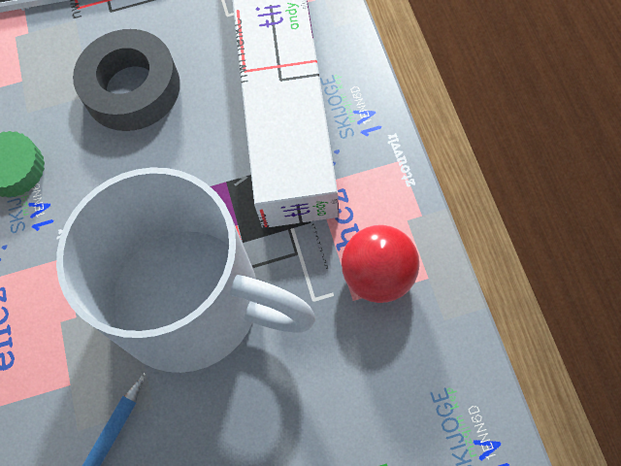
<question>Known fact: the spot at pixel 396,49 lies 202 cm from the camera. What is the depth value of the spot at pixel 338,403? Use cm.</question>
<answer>49</answer>
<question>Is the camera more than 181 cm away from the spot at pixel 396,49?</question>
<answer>yes</answer>
